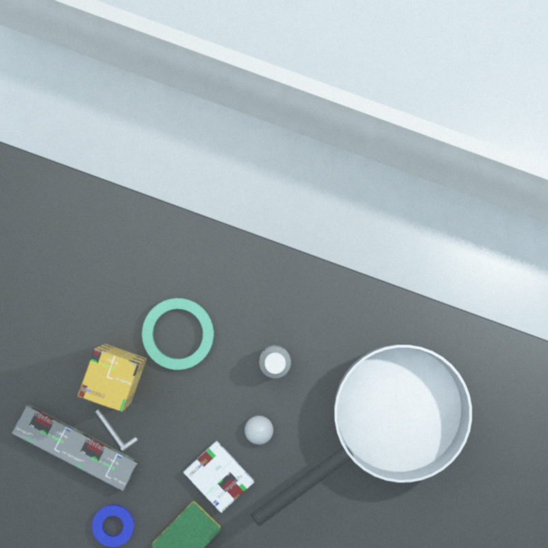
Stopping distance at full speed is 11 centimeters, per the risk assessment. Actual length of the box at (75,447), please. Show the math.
Distance from the camera ≈ 341.6 cm
Opposite edges: (20, 418), (130, 476)
Apparent size = √((130 − 20)² + (476 − 418)²) = 124 px
Focal length ≈ 2290 px
True size = distance from the camera × apparent size ÷ focal length = 341.6 × 124 ÷ 2290 = 18.5 cm
